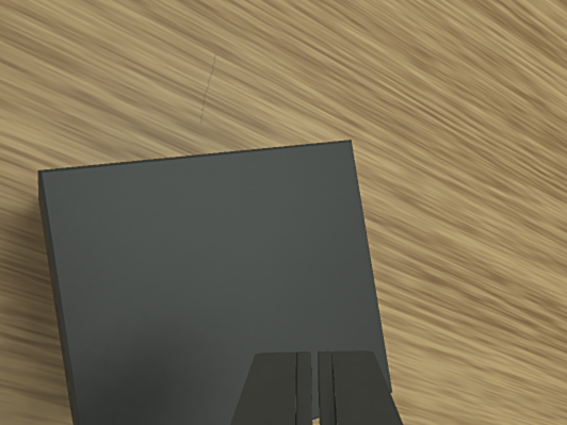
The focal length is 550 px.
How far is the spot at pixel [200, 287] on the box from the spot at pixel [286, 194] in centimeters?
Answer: 3.5
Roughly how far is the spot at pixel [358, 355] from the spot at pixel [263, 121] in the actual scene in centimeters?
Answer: 15.2
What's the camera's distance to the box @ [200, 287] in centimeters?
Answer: 14.1
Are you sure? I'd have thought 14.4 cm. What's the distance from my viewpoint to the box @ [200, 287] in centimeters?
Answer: 14.1
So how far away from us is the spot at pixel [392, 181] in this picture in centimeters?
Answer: 25.2
